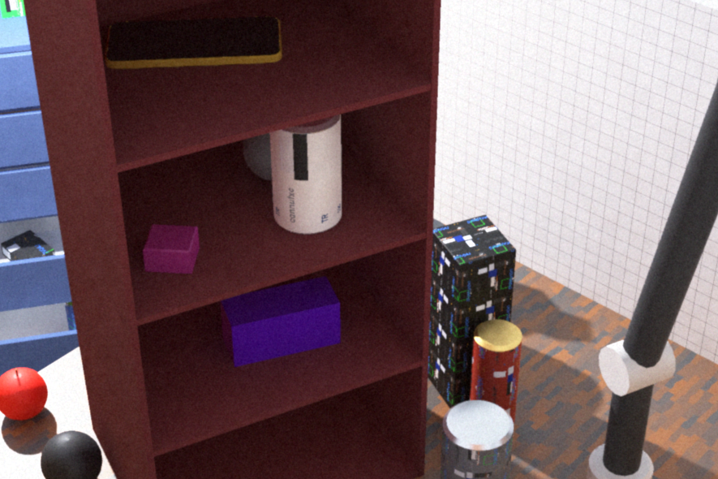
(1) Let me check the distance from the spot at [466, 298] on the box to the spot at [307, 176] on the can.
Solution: 0.31 metres
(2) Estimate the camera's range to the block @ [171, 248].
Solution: 1.29 metres
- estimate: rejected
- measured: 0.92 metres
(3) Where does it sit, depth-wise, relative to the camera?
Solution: 0.92 metres
